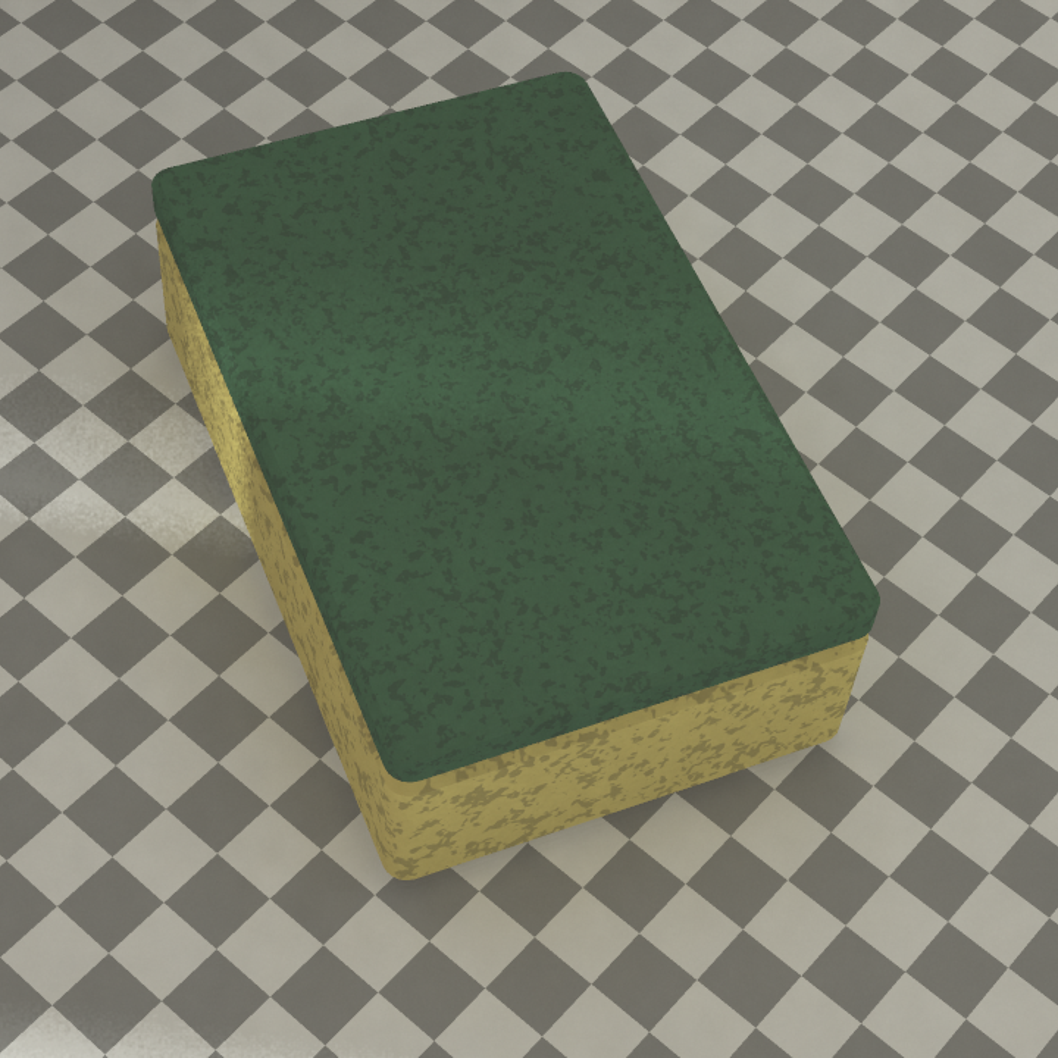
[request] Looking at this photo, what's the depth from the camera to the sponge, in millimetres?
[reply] 255 mm
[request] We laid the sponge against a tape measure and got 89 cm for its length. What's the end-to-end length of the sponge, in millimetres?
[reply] That 89 cm doesn't fit this picture. I'd estimate 89 mm.
